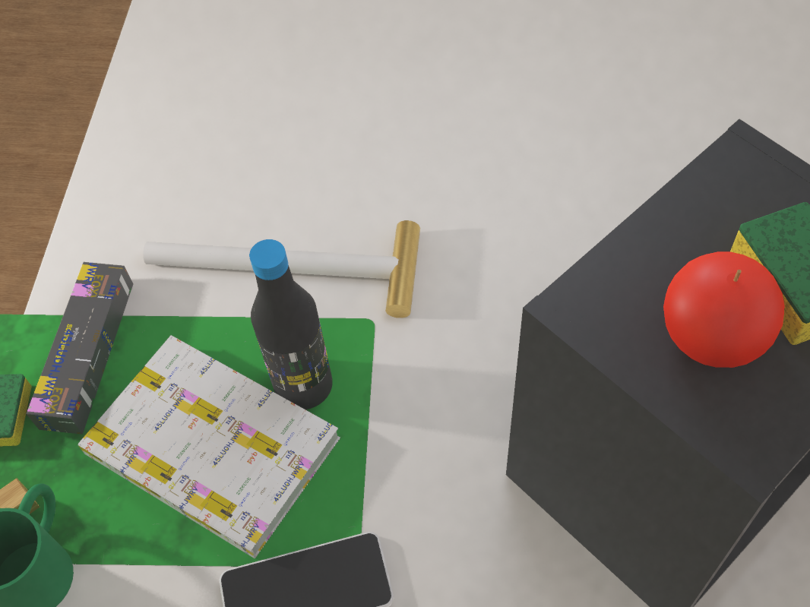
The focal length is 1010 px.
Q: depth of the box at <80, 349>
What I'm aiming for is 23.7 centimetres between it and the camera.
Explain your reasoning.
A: Actual size ≈ 18.4 cm
Endpoints: (52, 430), (108, 264)
Apparent size = √((108 − 52)² + (430 − 264)²) = 175 px
Distance = focal length × actual size / apparent size = 1010 × 18.4 / 175 = 106.2 cm
